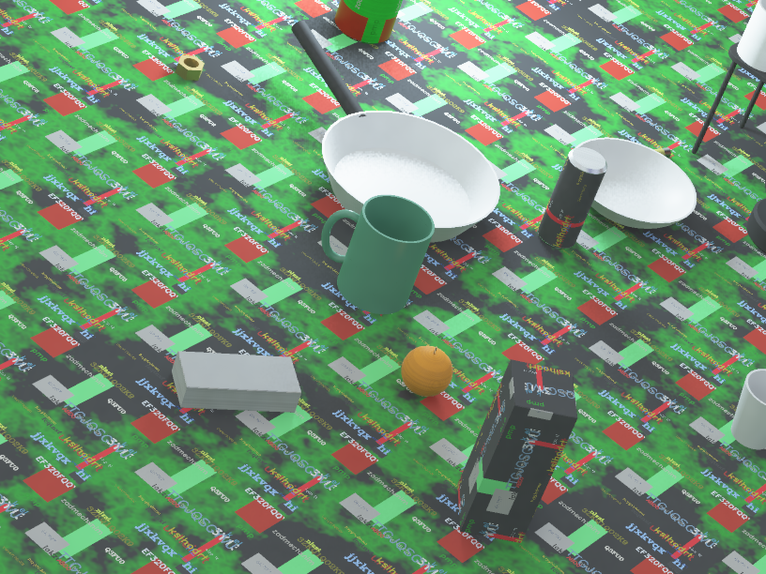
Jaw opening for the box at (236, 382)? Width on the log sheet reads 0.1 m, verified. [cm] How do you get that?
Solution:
True size ≈ 10.0 cm (given)
There's nothing to calculate: the width is 10.0 cm.
